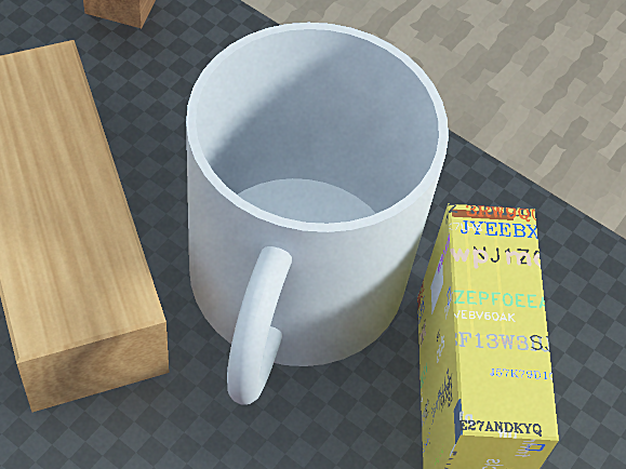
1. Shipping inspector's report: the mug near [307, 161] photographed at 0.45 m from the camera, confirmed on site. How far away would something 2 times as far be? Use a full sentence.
It works out to 0.9 m.
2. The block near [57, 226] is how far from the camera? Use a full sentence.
The block near [57, 226] sits 0.395 m from the camera.
